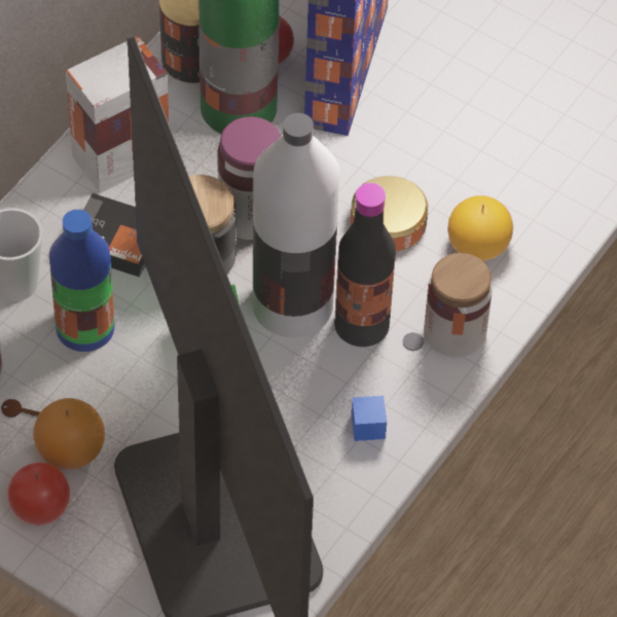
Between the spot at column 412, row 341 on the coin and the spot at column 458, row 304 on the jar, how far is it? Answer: 0.11 m.
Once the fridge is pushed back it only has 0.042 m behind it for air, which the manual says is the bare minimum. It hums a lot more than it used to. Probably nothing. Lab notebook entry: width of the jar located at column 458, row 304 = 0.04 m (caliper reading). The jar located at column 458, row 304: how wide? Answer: 0.04 m.
